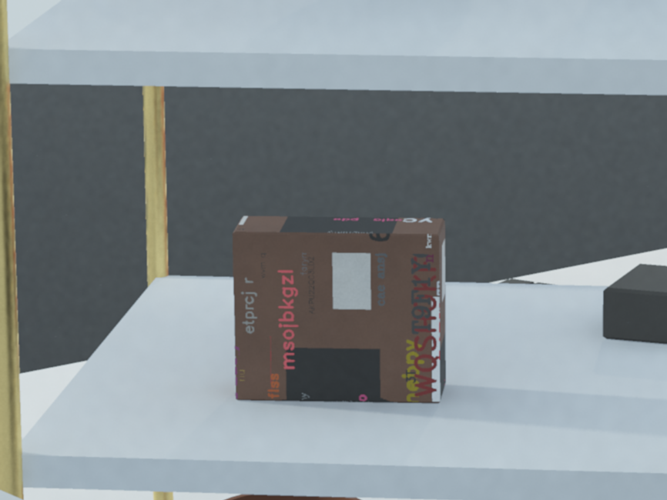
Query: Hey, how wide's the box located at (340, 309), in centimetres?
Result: 8 cm
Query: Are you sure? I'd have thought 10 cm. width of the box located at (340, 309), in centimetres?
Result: 8 cm
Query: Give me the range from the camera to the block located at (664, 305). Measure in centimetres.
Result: 155 cm
